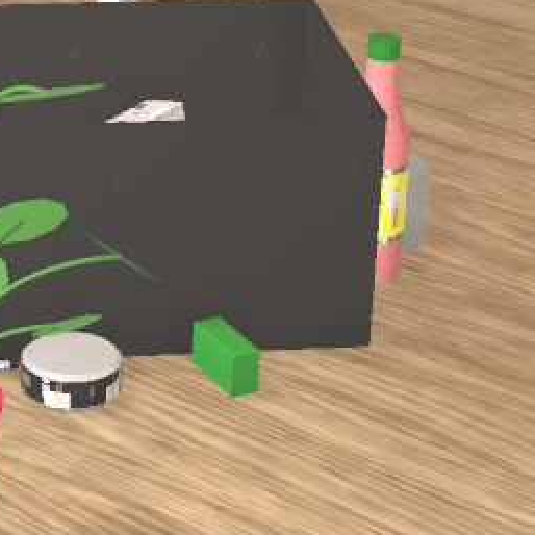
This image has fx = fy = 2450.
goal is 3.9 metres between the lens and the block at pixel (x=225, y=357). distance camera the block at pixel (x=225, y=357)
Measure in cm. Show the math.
Actual size ≈ 7.4 cm
Edges: (194, 330), (257, 384)
Apparent size = √((257 − 194)² + (384 − 330)²) = 83 px
Distance = focal length × actual size / apparent size = 2450 × 7.4 / 83 = 218.4 cm
